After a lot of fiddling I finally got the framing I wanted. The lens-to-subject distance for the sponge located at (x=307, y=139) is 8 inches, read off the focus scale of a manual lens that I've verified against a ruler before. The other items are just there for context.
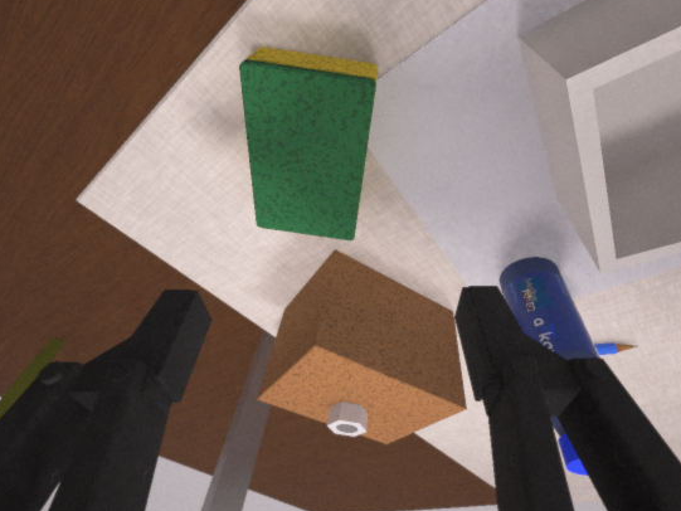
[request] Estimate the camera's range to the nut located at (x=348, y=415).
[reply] 11 inches from the camera.
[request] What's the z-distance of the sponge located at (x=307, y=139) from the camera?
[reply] From what you told me, 8 inches.
